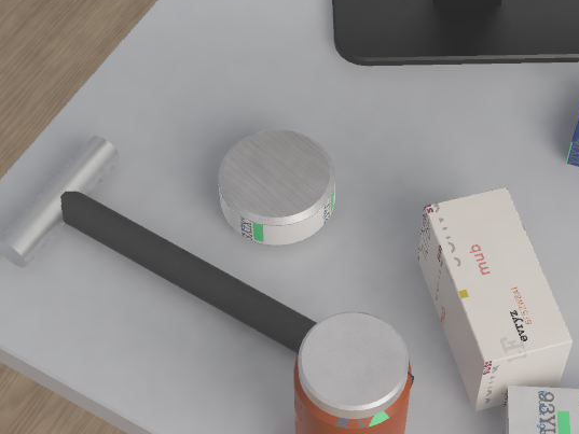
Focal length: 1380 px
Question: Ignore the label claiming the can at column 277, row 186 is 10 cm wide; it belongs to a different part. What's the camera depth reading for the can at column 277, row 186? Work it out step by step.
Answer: Physical size: about 8.3 cm
Endpoints: (219, 187), (334, 187)
Apparent size = 334 - 219 = 115 px
Distance from the camera = focal length * physical size / apparent size = 1380 * 8.3 / 115 = 99.6 cm
